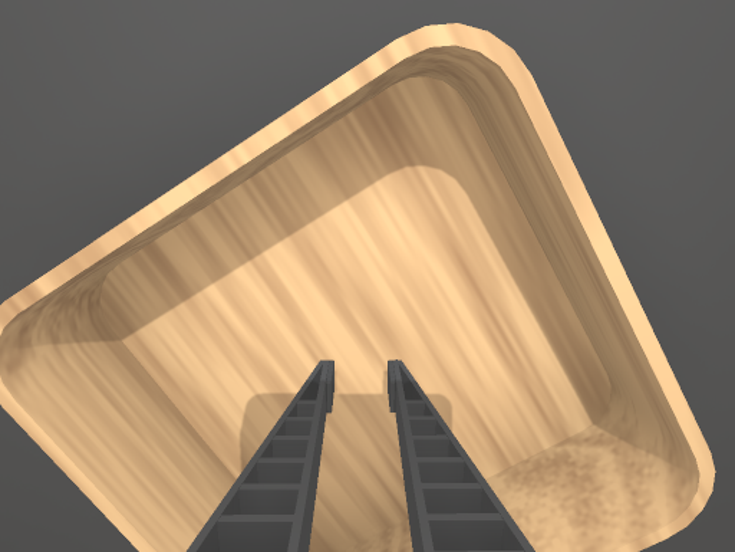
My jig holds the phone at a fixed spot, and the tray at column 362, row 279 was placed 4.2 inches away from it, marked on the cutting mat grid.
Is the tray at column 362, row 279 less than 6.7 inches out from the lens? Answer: Yes
